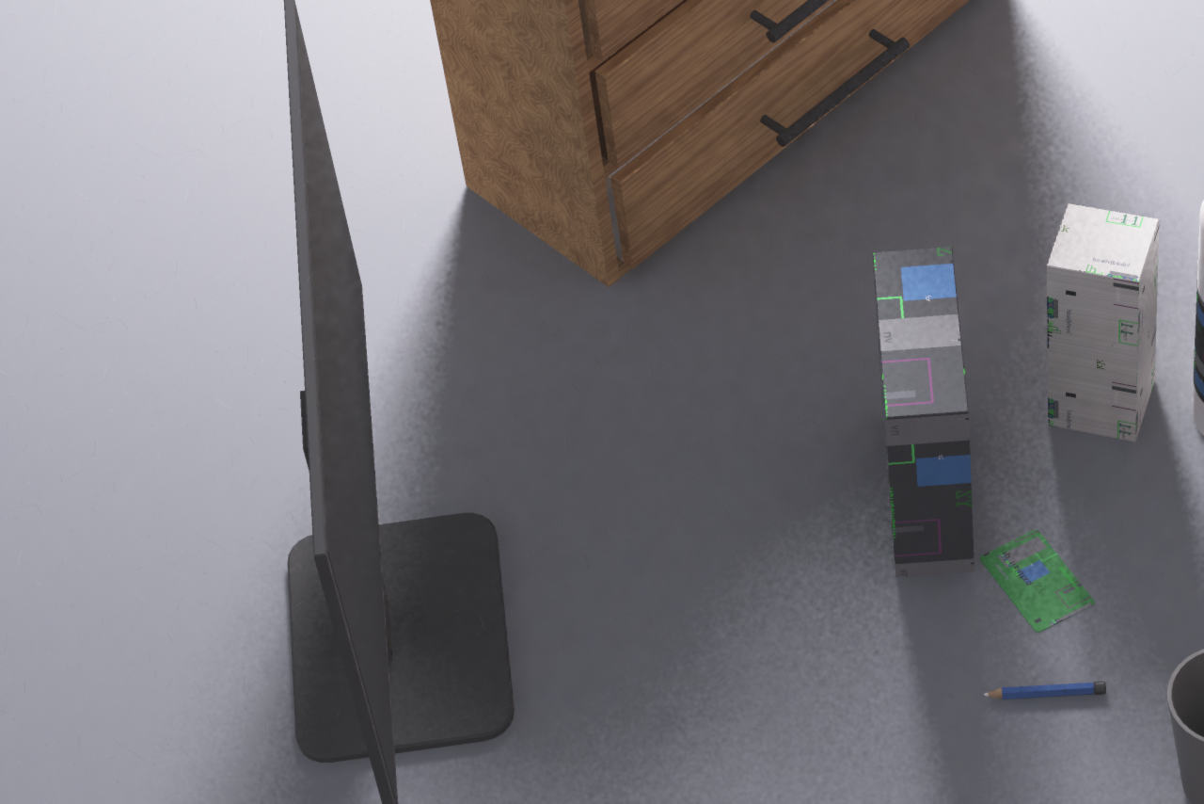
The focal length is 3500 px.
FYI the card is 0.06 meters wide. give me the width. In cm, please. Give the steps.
Physical span: about 6.0 cm (from the question)
There's nothing to calculate: the width is 6.0 cm.
